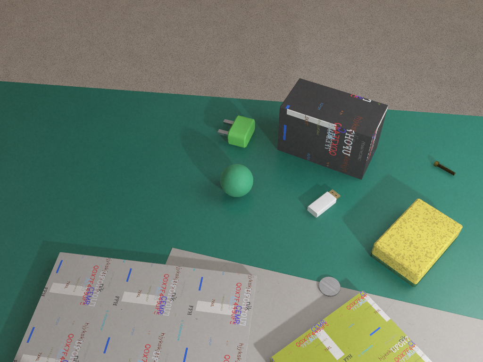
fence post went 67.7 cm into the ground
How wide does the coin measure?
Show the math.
Distance ~ 59.3 cm
Opposite edges: (319, 286), (340, 286)
Size in pixels = 340 - 319 = 21 px
Focal length ~ 520 px
Real size = distance * size in pixels / focal length = 59.3 * 21 / 520 = 2.4 cm
